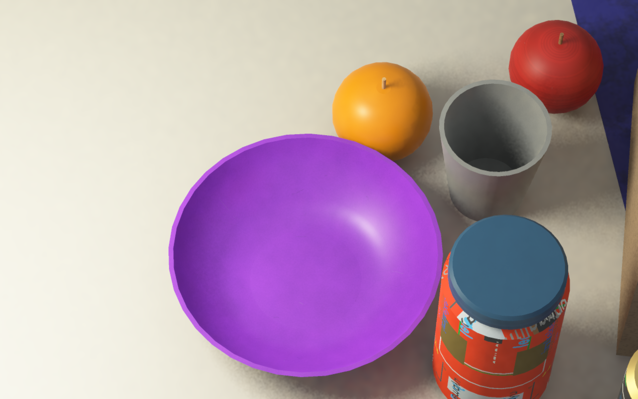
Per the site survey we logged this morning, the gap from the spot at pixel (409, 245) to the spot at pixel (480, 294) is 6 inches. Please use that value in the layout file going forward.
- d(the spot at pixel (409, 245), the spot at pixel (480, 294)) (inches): 6
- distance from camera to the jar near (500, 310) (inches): 46.2
